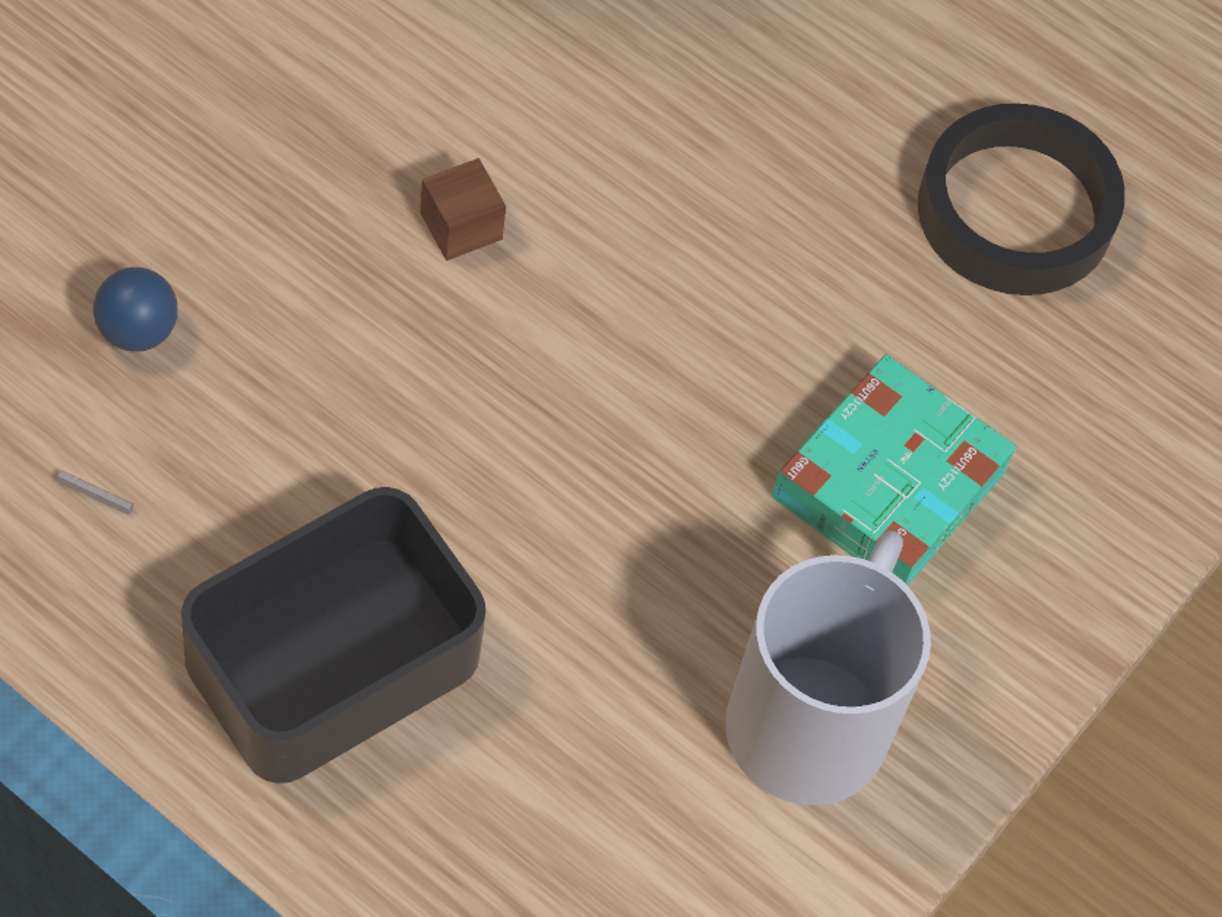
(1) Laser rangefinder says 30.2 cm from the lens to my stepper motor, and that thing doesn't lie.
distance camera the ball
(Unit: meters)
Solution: The depth is 1.39 m.
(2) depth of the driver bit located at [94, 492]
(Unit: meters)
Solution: About 1.38 m from the camera.
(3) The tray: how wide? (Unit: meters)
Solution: That'd be about 0.13 m.
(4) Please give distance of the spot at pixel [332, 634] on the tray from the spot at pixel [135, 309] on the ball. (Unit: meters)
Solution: Roughly 0.18 m in a straight line.
